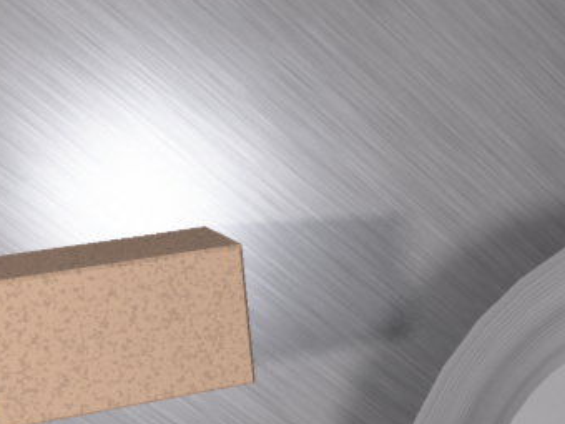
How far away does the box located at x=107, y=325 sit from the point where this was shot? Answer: The camera is separated from the box located at x=107, y=325 by 172 mm.
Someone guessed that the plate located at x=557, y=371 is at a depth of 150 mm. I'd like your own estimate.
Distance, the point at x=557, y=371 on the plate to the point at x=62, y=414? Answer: As the crow flies, the point at x=557, y=371 on the plate to the point at x=62, y=414 is 152 mm.
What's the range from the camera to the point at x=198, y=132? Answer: The range from the camera to the point at x=198, y=132 is 210 mm.
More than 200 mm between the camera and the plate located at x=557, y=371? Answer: yes
